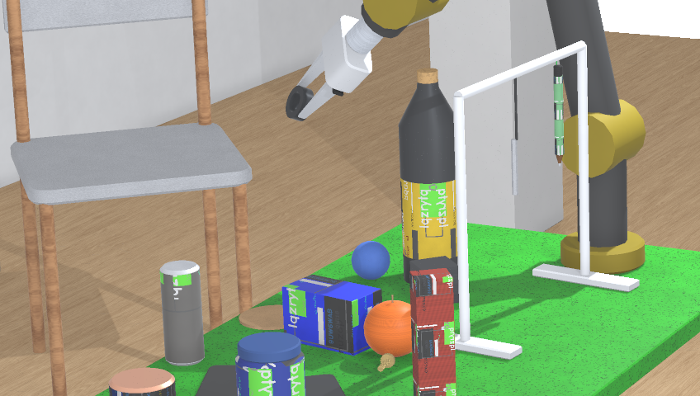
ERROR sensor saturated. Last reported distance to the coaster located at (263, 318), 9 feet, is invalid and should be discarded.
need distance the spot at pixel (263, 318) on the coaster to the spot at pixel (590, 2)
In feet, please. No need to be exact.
2 feet
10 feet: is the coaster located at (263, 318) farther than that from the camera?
Yes
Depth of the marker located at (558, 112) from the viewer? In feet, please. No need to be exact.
12 feet
